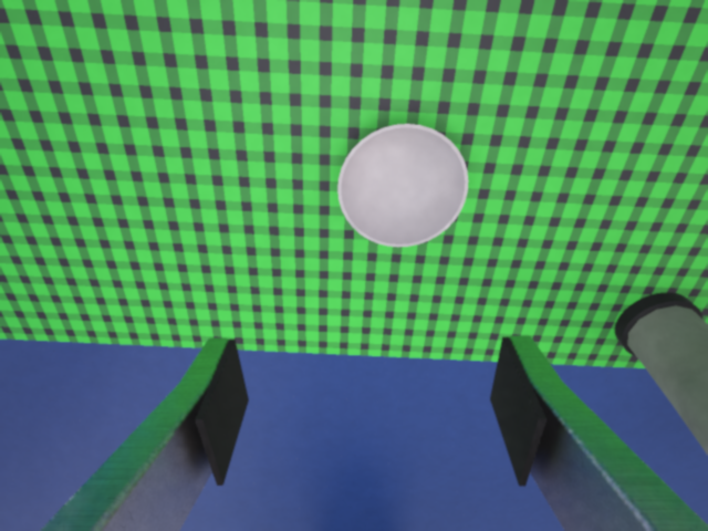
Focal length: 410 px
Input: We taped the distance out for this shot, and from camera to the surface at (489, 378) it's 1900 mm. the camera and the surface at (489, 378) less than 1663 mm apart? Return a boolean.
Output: false
